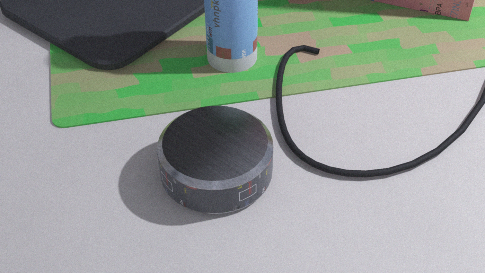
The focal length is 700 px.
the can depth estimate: 49.5cm.
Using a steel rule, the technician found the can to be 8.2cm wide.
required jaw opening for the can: 8.2cm.
